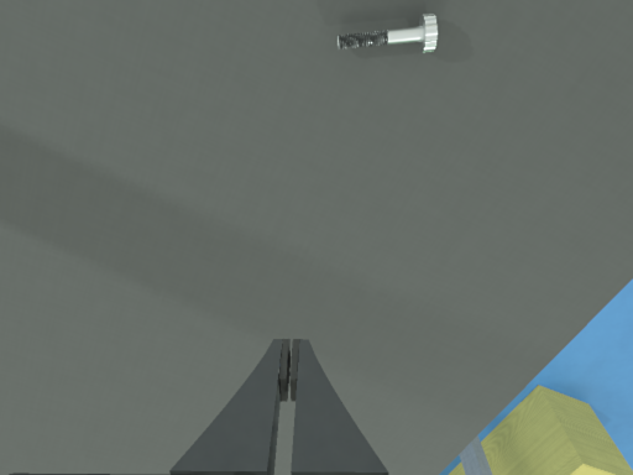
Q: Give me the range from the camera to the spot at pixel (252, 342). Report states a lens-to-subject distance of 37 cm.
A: 37 cm
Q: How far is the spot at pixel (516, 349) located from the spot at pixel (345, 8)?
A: Roughly 29 cm
